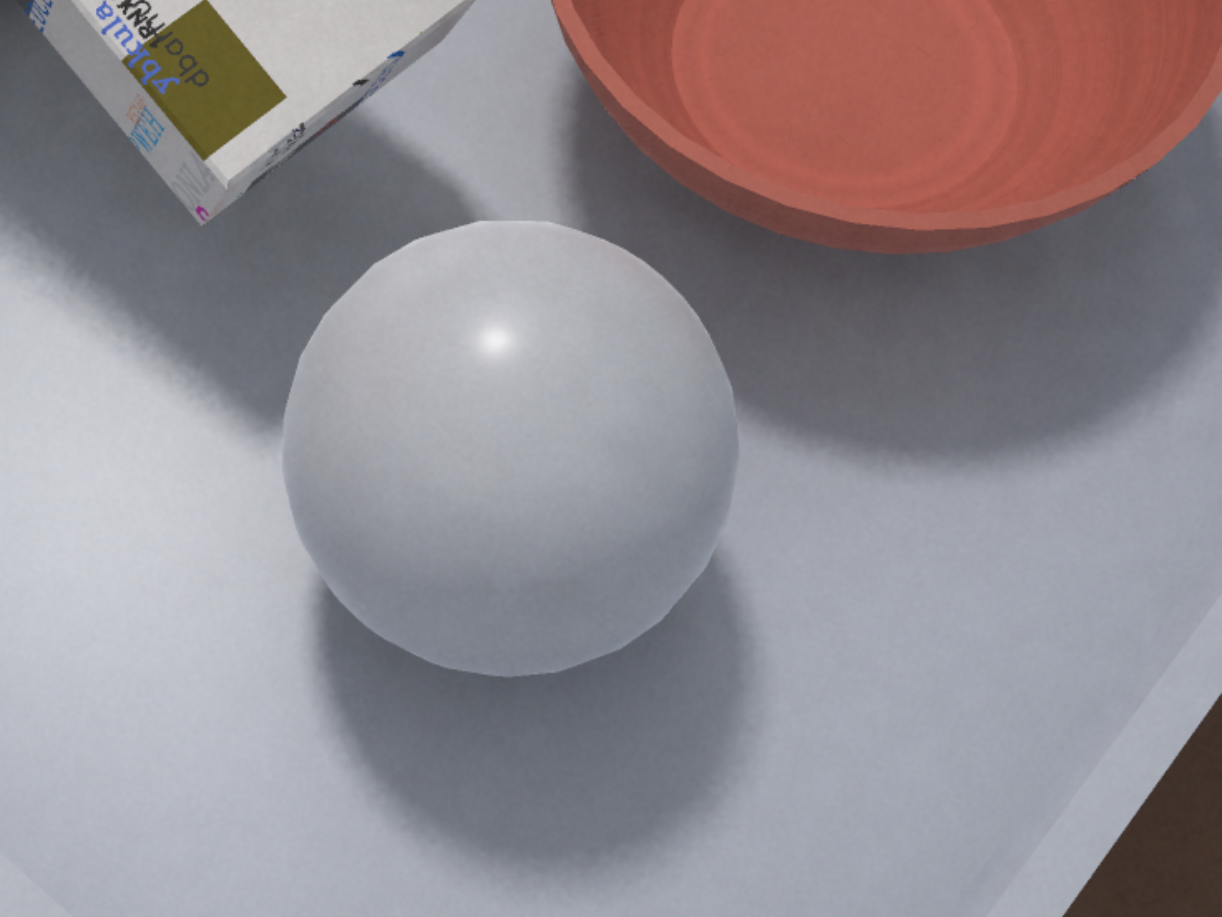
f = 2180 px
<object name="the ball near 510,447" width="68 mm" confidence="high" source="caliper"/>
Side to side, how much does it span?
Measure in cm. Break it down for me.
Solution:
True size ≈ 6.8 cm (from the question)
So the width is 6.8 cm.
